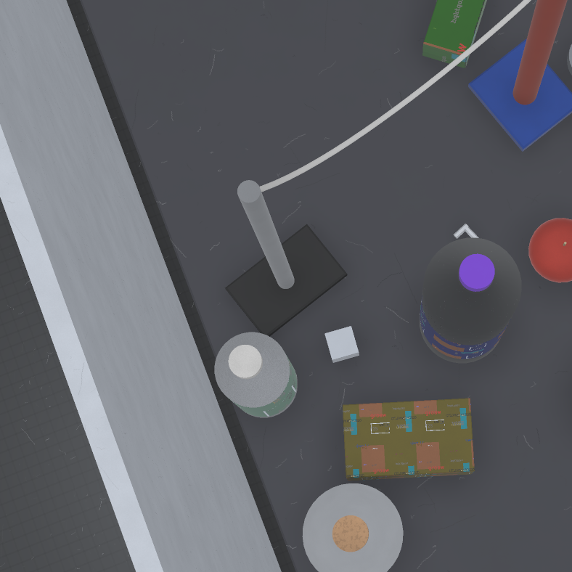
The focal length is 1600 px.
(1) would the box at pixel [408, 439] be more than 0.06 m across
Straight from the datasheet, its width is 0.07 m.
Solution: yes
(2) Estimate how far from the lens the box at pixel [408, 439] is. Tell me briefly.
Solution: Depth: 1.47 m.
